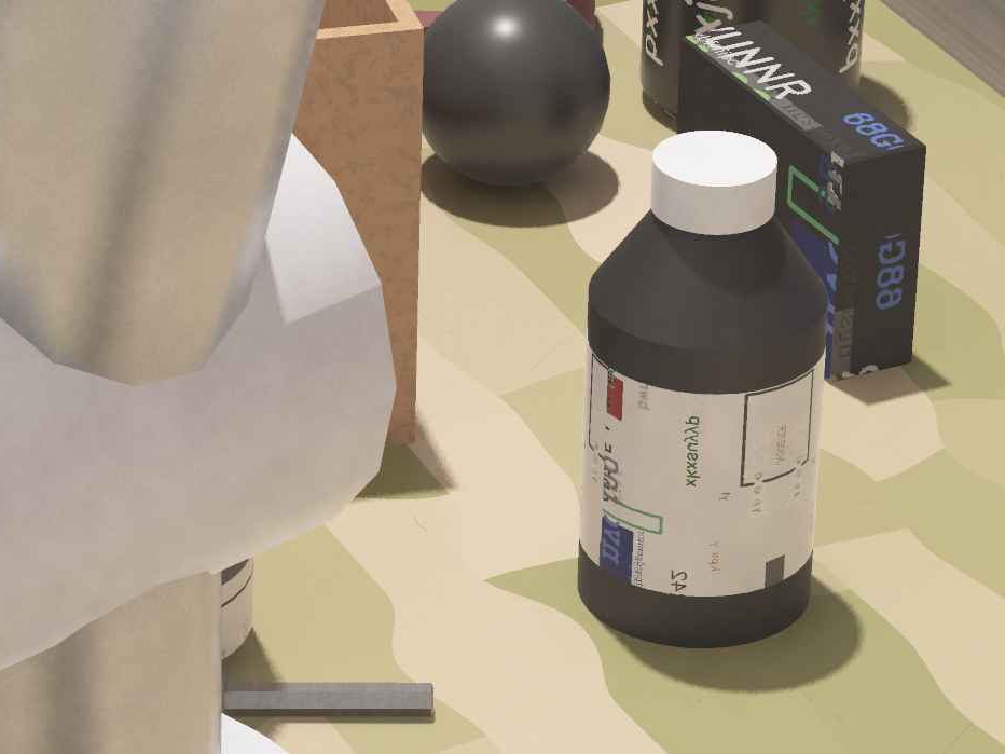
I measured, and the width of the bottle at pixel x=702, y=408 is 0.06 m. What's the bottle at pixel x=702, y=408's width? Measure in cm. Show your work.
Actual span = 6.0 cm, as given
So the width is 6.0 cm.
